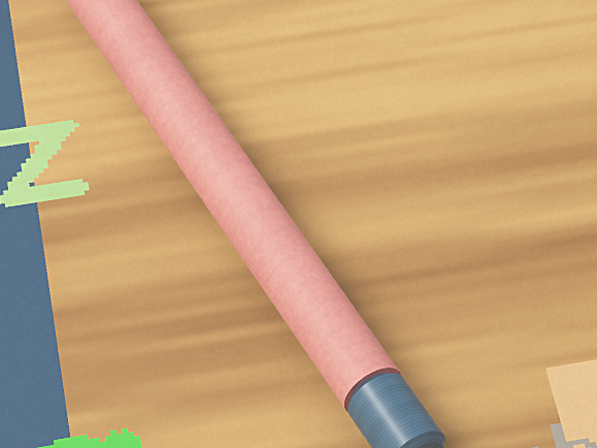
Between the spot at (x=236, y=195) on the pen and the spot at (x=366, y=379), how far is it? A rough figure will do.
0.04 m
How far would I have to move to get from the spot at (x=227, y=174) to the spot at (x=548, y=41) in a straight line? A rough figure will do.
0.06 m
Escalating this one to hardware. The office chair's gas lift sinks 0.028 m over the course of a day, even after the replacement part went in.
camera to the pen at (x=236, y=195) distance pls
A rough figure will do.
0.38 m
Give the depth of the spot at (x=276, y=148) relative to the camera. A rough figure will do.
0.39 m
